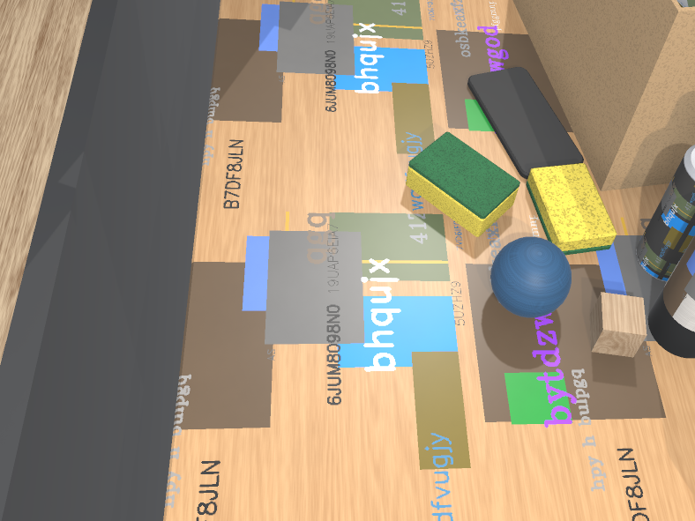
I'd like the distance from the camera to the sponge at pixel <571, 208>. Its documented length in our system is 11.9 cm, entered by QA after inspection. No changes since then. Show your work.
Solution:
Actual span = 11.9 cm, as given
Opposite edges: (554, 166), (588, 251)
Span in the image = sqrt((588 - 554)^2 + (251 - 166)^2) = 92 px
Focal length: about 890 px
Distance from the camera = focal length * actual span / span in the image = 890 * 11.9 / 92 = 115.1 cm
